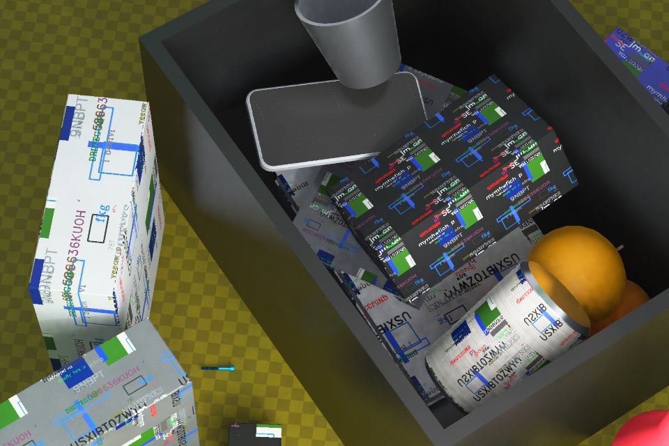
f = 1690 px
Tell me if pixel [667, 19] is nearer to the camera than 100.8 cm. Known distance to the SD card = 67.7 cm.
nope
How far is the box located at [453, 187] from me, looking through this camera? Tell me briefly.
127.5 cm or so.
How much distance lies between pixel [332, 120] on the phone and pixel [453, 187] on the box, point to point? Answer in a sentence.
It's about 12.9 cm.
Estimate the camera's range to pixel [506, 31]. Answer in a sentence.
That's 141.3 cm.
